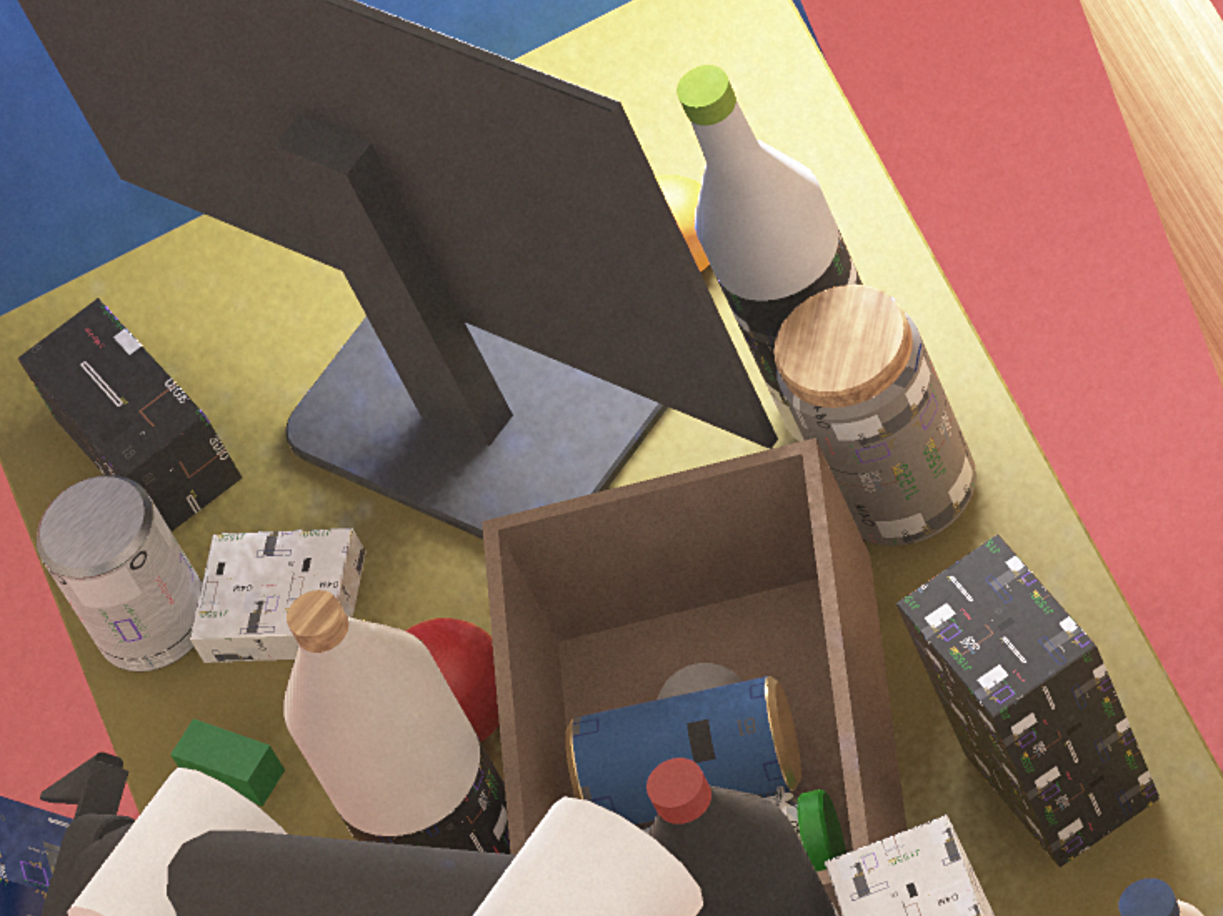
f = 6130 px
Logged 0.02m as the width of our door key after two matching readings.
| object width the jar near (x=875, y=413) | 0.08m |
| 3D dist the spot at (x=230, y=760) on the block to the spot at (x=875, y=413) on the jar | 0.44m |
